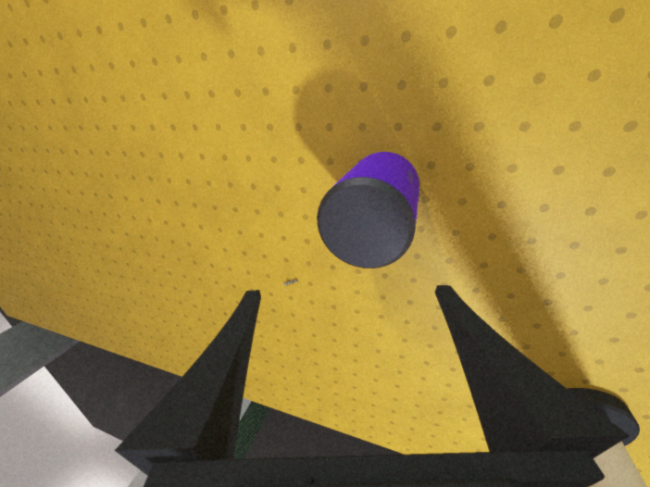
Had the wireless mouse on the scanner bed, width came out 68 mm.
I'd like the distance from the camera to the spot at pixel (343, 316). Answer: 393 mm
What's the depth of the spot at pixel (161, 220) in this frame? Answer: 427 mm
